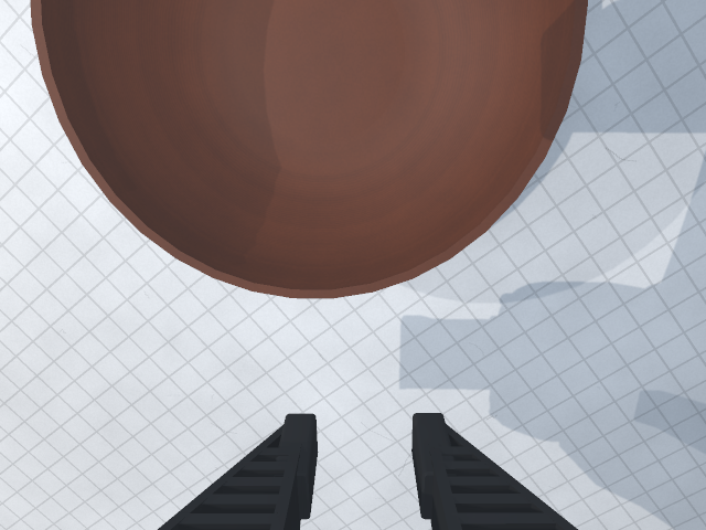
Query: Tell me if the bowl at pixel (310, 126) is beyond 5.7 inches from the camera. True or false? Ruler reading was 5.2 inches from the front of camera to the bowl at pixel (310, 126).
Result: False.
